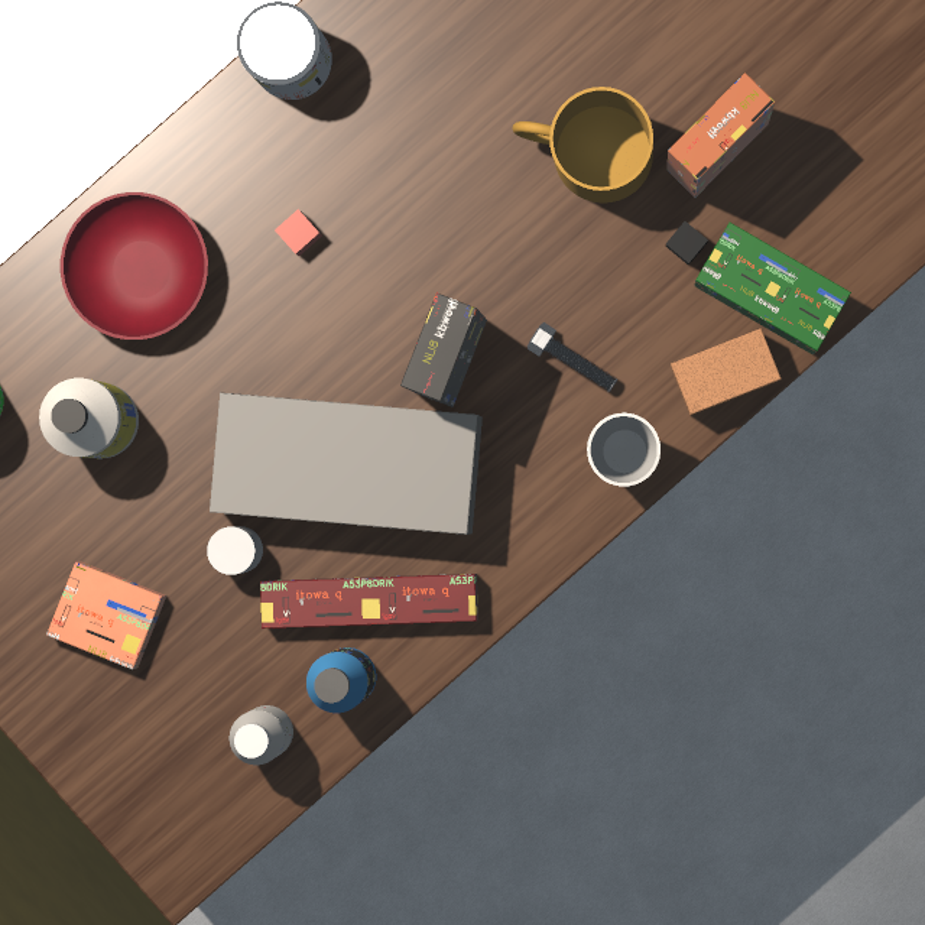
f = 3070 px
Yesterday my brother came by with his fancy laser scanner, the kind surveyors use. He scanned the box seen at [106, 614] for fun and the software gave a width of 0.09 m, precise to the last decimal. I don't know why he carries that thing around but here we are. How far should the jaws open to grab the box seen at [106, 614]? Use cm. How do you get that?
True size = 9.0 cm (as stated)
So the width is 9.0 cm.
